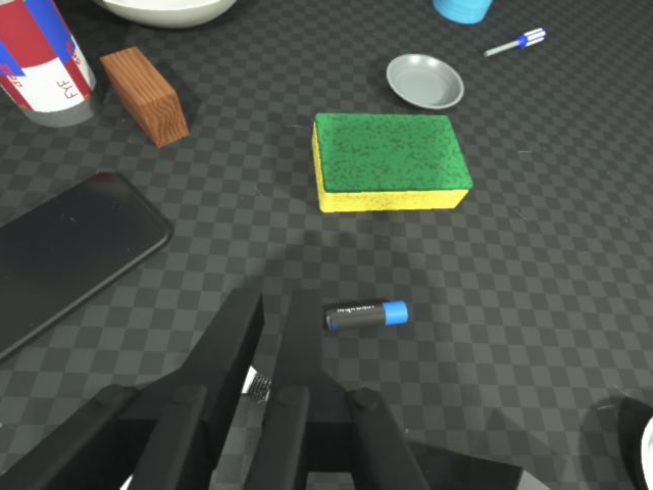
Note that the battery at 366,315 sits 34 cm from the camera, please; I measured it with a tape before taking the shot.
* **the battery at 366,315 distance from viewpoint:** 34 cm.
